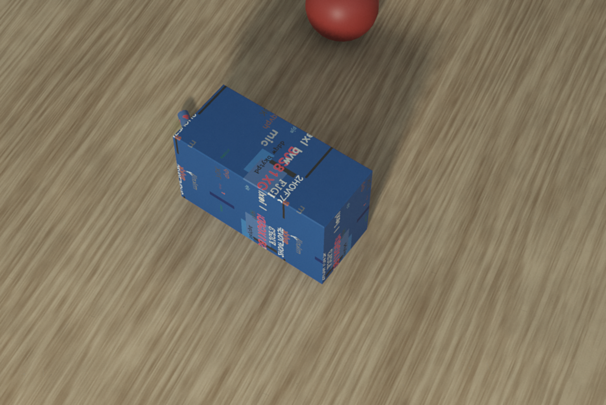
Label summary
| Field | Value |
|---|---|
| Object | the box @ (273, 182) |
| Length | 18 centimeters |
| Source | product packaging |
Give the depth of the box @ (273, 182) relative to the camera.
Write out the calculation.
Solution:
Physical span = 18.0 cm, as given
Edge pixels: (183, 125), (360, 236)
Apparent span = √((360 - 183)² + (236 - 125)²) = 209 px
Focal length ≈ 1150 px
Depth = focal length × physical span / apparent span = 1150 × 18.0 / 209 = 99.0 cm
